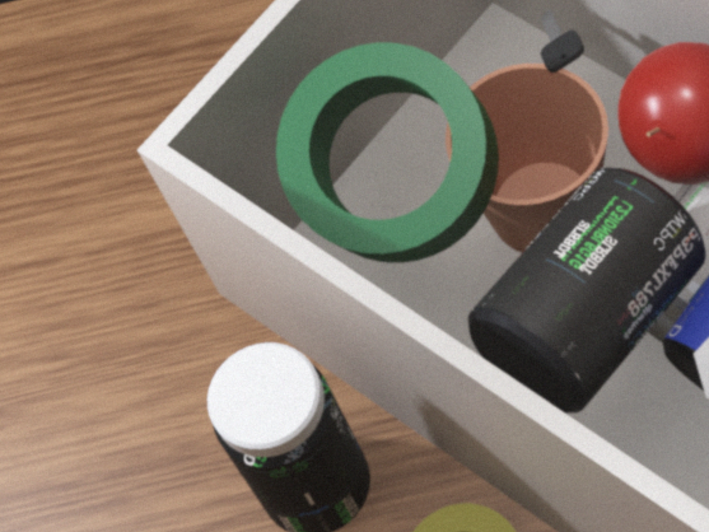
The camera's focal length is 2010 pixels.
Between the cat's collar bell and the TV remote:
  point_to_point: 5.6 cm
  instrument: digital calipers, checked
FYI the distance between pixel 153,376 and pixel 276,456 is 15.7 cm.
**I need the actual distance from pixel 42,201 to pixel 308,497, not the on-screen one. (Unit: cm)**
25.4 cm

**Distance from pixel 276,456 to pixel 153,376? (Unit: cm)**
15.7 cm

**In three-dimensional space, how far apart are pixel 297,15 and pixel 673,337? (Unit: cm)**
22.4 cm

